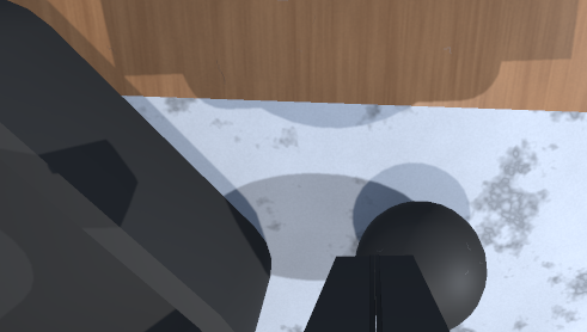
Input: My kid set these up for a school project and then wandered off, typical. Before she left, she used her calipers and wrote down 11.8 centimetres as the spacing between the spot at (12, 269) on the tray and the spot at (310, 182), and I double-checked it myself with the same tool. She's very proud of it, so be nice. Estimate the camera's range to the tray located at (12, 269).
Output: about 19.6 centimetres
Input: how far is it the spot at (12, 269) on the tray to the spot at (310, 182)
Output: 11.8 centimetres
